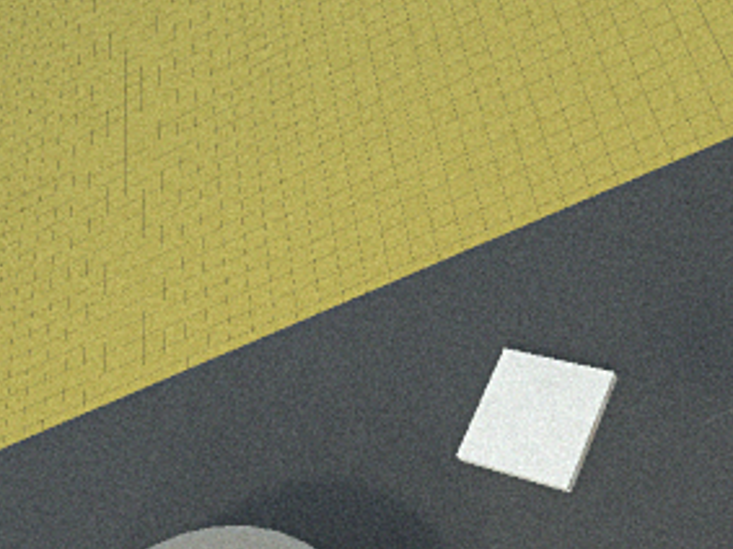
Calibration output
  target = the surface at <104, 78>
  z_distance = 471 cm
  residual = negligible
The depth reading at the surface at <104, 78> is 471 cm.
